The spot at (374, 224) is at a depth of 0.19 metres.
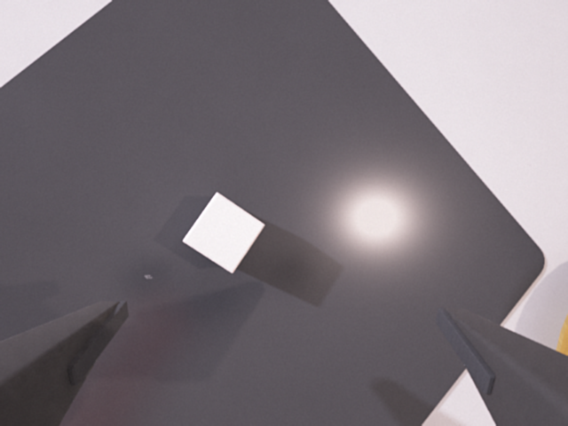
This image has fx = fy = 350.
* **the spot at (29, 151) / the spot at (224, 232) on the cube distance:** 0.096 metres
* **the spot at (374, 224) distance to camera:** 0.19 metres
